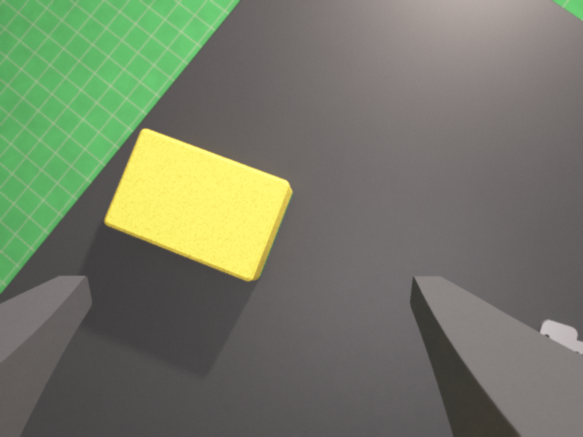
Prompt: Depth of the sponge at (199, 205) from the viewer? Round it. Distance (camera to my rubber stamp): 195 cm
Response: 29 cm.

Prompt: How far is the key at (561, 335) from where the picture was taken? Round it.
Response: 30 cm.

